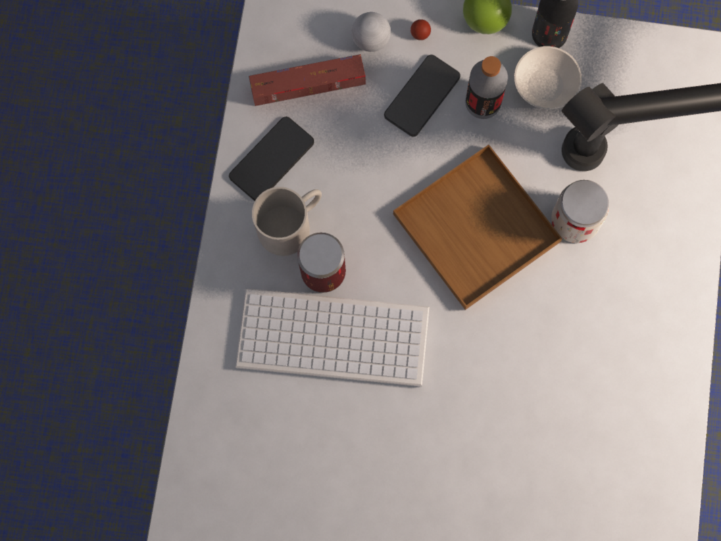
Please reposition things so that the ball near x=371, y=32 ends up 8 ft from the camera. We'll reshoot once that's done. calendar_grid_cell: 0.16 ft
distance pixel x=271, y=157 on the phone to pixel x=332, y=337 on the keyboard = 1.1 ft
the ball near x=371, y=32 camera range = 7.1 ft
